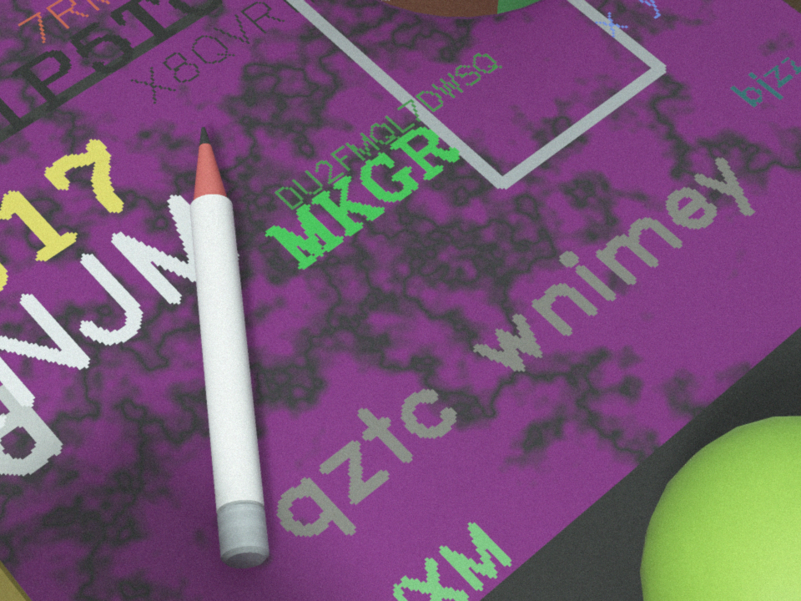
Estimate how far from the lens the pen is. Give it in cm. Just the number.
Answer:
36
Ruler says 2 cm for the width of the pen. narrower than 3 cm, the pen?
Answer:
Yes.
